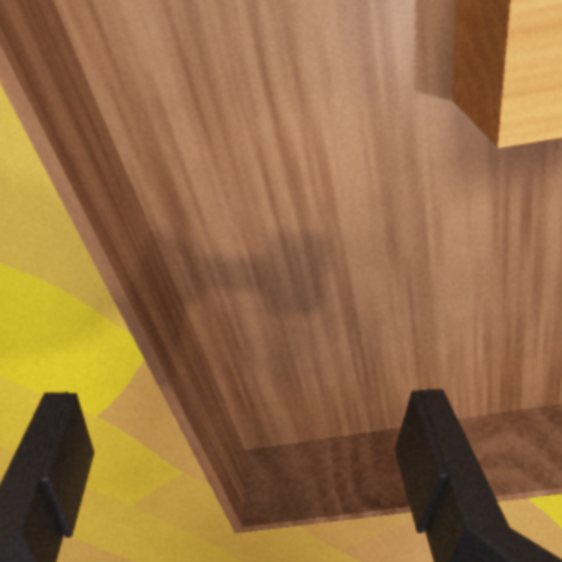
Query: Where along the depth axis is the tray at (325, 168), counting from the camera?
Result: About 145 millimeters
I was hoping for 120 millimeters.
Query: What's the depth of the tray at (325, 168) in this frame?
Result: About 145 millimeters
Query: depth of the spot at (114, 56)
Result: About 126 millimeters
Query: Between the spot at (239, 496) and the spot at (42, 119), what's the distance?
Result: About 147 millimeters
